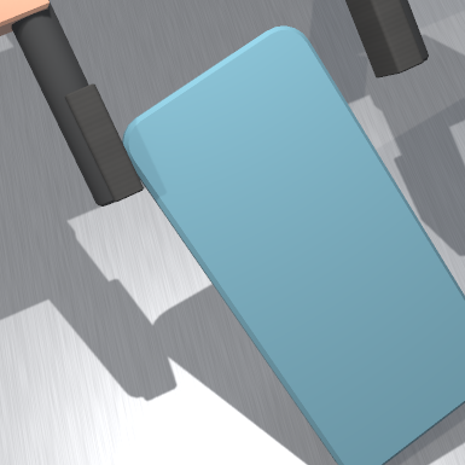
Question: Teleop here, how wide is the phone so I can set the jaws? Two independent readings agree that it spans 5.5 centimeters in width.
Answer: 5.5 centimeters

